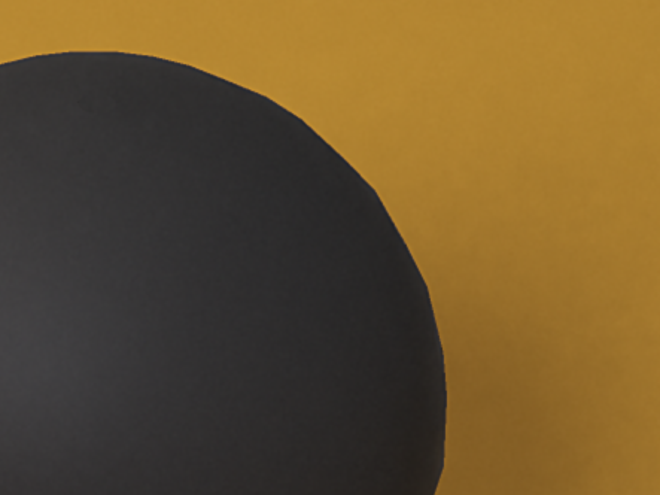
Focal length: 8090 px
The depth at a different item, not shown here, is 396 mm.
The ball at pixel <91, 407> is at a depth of 778 mm.
